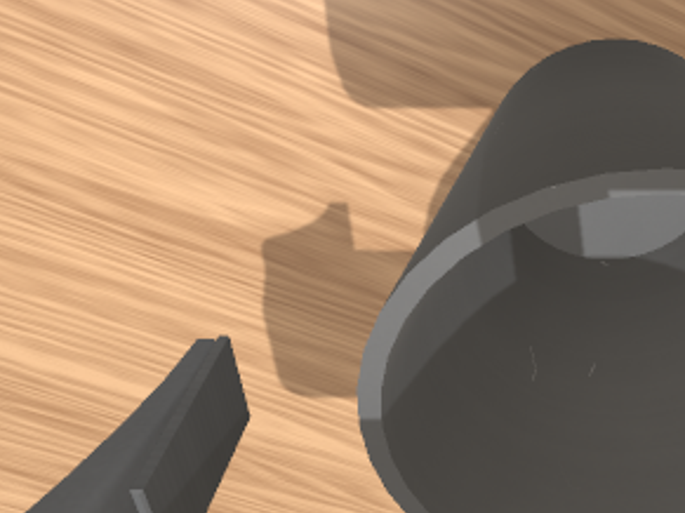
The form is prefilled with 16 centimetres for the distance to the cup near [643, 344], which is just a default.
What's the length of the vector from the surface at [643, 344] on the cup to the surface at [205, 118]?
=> 10.1 centimetres.
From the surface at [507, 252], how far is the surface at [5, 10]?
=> 10.7 centimetres.
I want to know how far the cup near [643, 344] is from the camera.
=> 14.7 centimetres.
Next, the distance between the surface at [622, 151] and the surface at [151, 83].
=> 11.5 centimetres.
